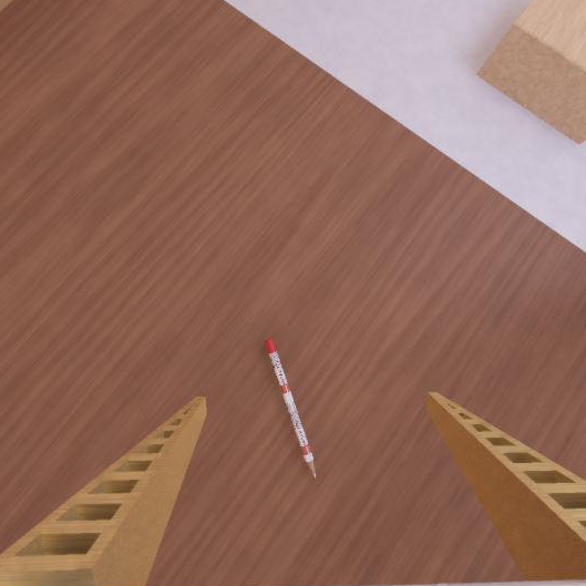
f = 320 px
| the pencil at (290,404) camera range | 11.5 inches |
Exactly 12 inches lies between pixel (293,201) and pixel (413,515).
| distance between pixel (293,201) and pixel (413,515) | 12 inches |
